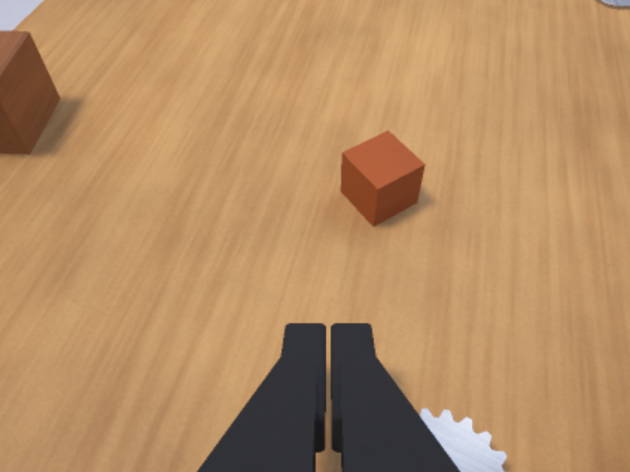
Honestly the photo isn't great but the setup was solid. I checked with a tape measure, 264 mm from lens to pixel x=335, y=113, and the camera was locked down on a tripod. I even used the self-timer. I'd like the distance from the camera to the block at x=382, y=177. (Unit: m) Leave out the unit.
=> 0.207
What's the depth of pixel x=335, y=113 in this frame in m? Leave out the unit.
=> 0.264
